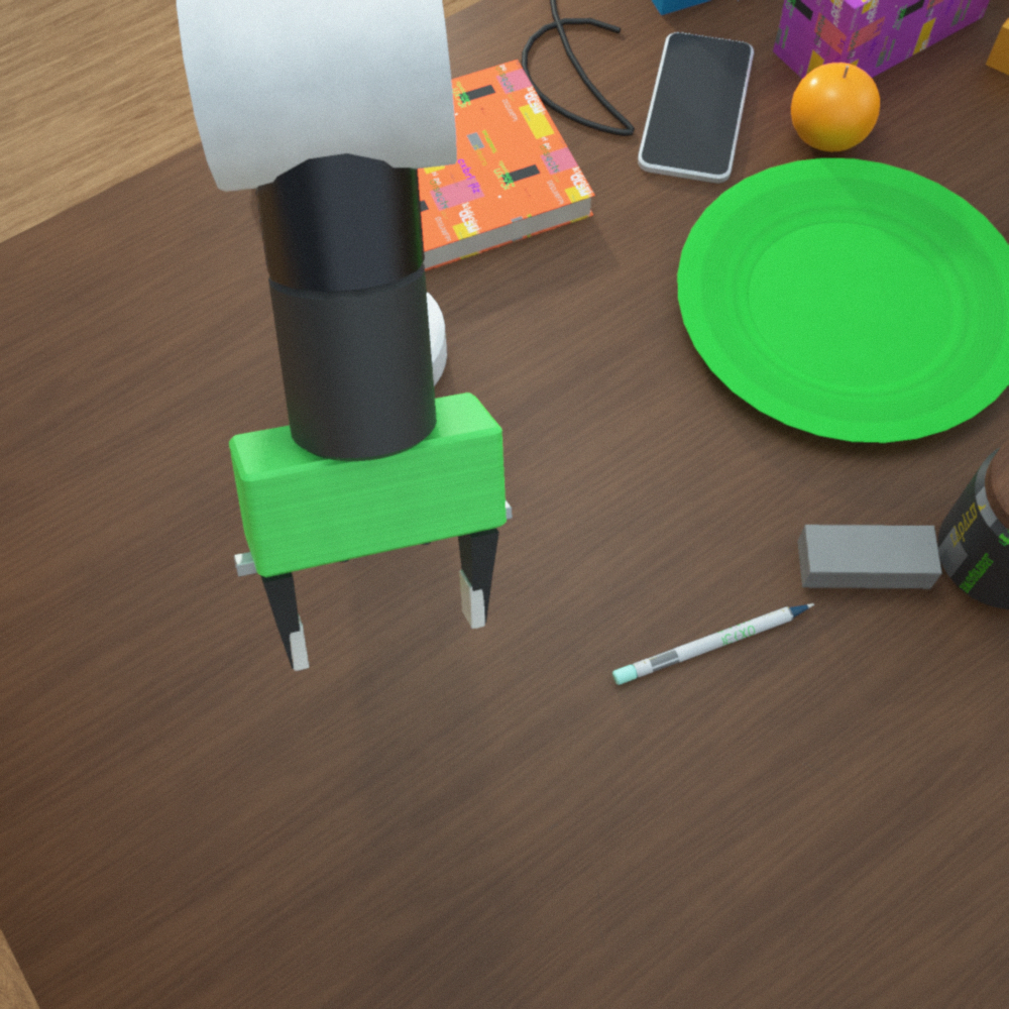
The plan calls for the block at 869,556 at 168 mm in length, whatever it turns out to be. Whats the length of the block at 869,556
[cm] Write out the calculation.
Depth ≈ 76.3 cm
Endpoints: (799, 556), (938, 556)
Apparent span = 938 - 799 = 139 px
Focal length ≈ 1210 px
Real span = depth * apparent span / focal length = 76.3 * 139 / 1210 = 8.8 cm
